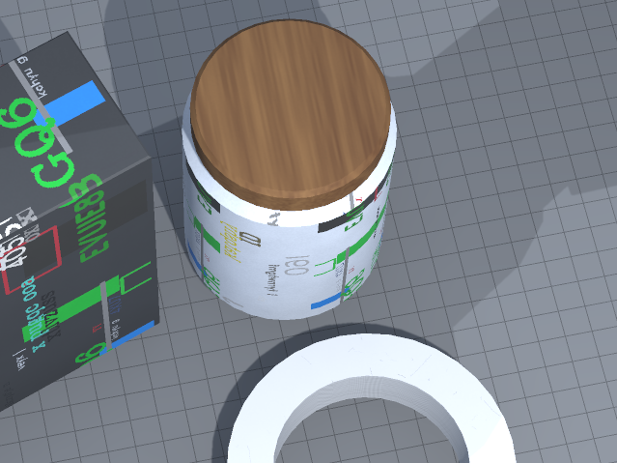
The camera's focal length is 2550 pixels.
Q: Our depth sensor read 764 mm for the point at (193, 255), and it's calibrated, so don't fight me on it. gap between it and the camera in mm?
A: 764
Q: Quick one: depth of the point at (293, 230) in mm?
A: 706
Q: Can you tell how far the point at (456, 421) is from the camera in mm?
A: 740
